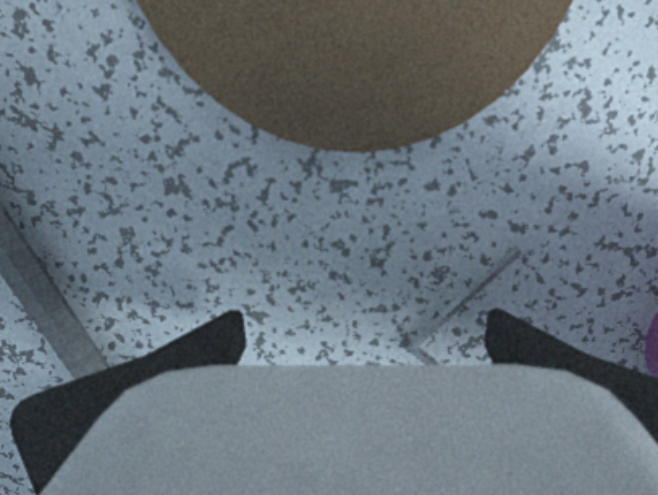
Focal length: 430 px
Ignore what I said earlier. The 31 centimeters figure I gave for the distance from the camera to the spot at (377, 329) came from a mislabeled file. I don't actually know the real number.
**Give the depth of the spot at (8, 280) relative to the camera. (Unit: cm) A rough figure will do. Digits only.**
12

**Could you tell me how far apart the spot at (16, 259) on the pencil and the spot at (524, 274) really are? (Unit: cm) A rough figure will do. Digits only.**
14

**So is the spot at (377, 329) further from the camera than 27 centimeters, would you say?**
No.

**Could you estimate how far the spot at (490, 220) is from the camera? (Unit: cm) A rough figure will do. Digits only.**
11

